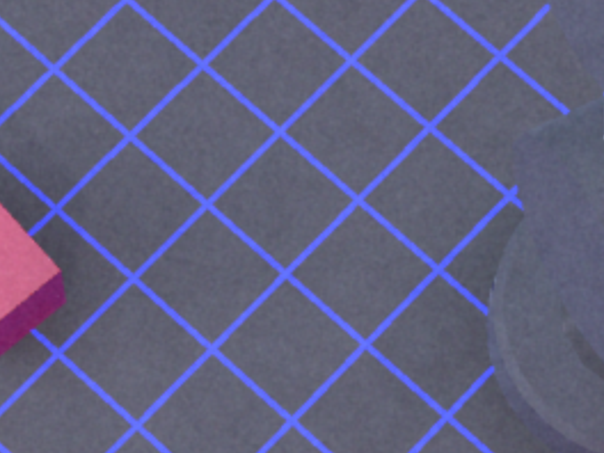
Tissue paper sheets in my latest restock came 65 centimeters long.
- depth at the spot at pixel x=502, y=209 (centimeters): 117.8
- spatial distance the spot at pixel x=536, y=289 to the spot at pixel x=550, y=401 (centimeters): 4.7
